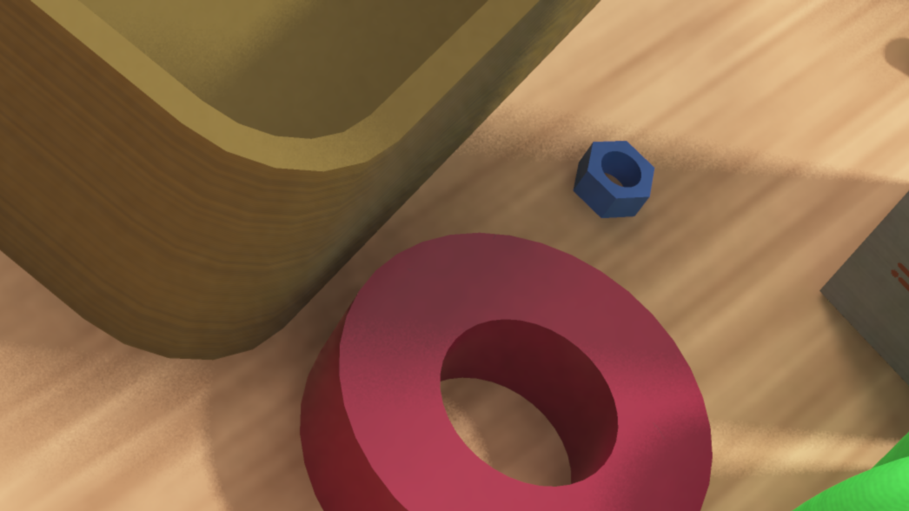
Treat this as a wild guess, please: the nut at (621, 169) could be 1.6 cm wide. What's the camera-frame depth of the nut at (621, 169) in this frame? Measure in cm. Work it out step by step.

Real span ≈ 1.4 cm
Opposite edges: (586, 153), (641, 205)
Apparent span = sqrt((641 - 586)^2 + (205 - 153)^2) = 76 px
Focal length ≈ 2570 px
Distance = focal length * real span / apparent span = 2570 * 1.4 / 76 = 47.3 cm
